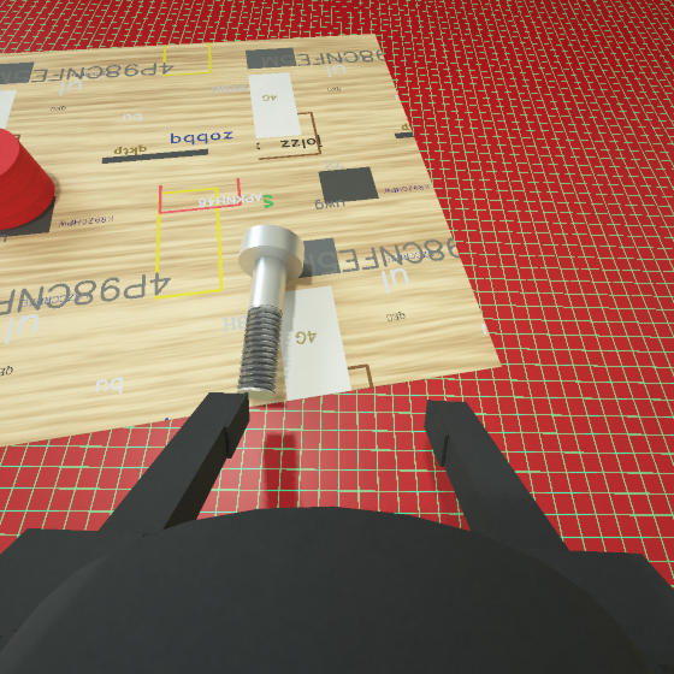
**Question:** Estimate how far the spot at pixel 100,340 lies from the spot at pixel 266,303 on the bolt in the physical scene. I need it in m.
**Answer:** 0.105

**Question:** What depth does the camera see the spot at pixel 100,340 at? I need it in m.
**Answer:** 0.209

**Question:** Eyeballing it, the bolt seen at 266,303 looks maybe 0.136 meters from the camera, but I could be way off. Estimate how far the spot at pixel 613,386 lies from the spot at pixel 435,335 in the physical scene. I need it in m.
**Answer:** 0.108

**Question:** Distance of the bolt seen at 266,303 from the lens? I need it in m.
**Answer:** 0.191

